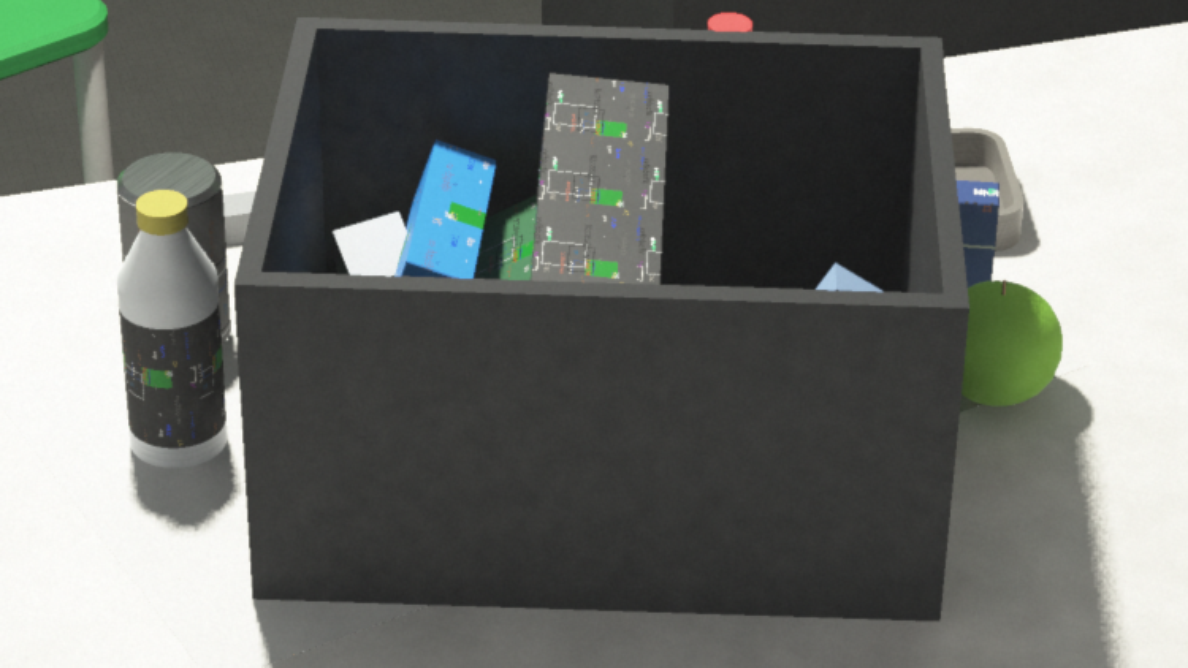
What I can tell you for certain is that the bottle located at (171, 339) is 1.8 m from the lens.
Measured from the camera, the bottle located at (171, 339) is 1.8 m away.
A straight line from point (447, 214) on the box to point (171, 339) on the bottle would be 0.17 m long.
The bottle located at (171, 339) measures 0.06 m across.
